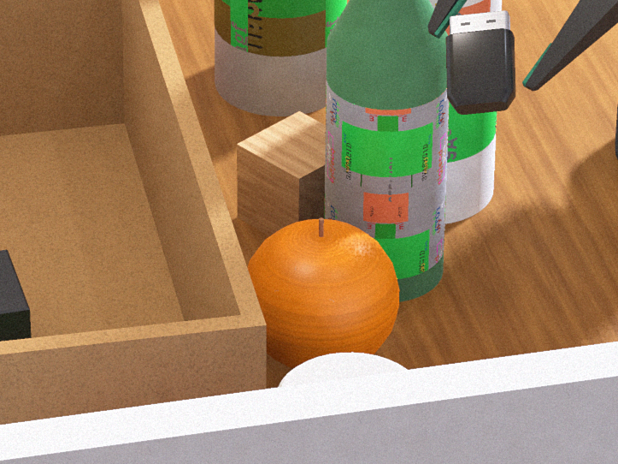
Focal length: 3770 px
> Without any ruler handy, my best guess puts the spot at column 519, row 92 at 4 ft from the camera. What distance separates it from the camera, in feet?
7.2 ft
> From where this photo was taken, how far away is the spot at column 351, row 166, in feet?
6.4 ft
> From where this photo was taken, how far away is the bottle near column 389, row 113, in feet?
6.4 ft
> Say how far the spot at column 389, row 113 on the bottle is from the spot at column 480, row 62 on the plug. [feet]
0.7 ft
